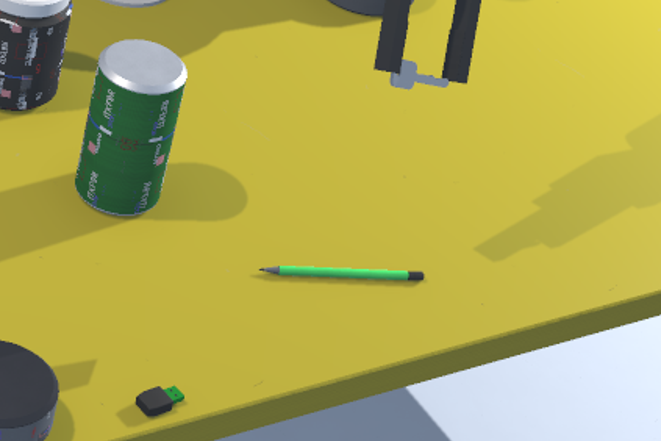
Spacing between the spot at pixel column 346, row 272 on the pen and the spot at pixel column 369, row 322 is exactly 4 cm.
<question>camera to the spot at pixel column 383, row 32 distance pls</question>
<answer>approximately 131 cm</answer>
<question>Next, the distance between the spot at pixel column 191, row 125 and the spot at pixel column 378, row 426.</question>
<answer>approximately 66 cm</answer>
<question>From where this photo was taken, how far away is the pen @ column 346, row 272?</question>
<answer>approximately 136 cm</answer>
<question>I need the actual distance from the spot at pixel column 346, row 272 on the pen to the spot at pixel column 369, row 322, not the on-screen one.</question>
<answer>4 cm</answer>
